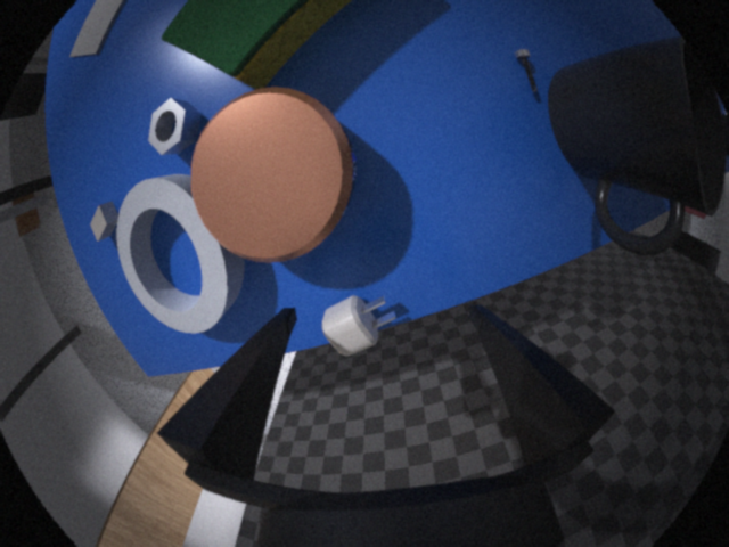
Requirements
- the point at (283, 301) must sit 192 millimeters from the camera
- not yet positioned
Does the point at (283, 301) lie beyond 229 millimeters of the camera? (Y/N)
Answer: N
